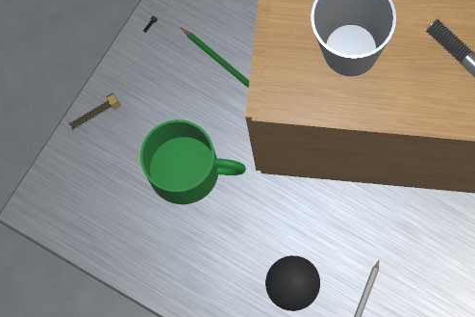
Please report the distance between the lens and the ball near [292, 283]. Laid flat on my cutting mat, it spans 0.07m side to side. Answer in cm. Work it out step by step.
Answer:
Actual size = 7.0 cm (your figure)
Edges: (265, 283), (319, 283)
Apparent size = 319 − 265 = 54 px
Focal length ≈ 1320 px
Depth = focal length × actual size / apparent size = 1320 × 7.0 / 54 = 171.1 cm
